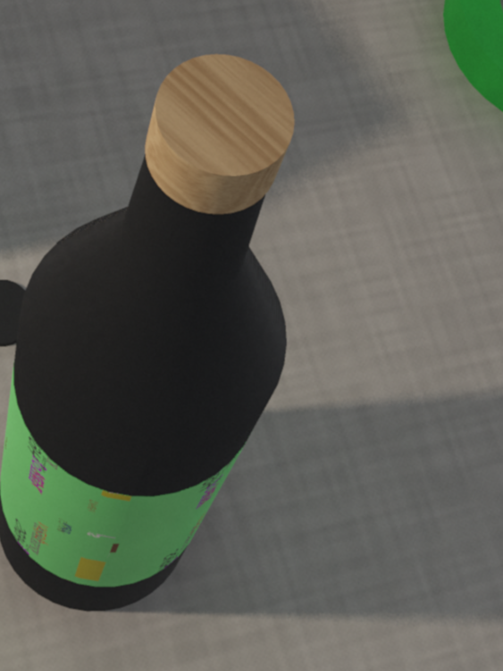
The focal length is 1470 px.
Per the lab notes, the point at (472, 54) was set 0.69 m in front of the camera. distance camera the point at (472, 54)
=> 0.69 m
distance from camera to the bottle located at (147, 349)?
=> 0.374 m
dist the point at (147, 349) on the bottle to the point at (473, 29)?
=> 0.367 m
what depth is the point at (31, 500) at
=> 0.48 m
